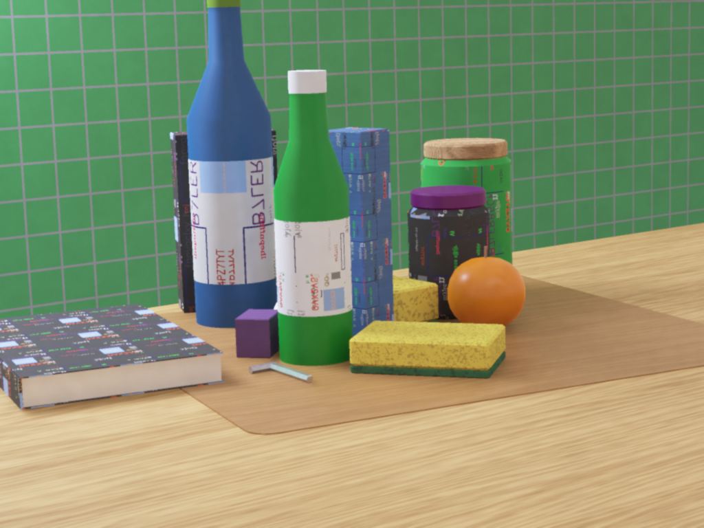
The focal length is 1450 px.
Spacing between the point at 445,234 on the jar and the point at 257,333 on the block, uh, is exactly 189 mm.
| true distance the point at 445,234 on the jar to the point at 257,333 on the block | 189 mm |
